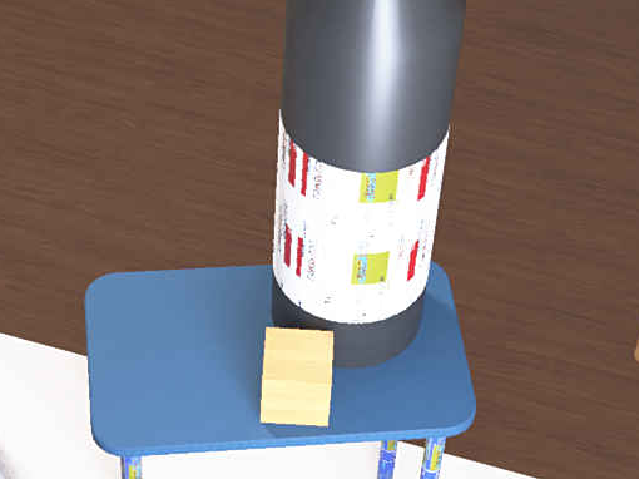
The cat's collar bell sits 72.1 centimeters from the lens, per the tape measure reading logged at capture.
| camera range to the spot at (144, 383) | 102.5 centimeters |
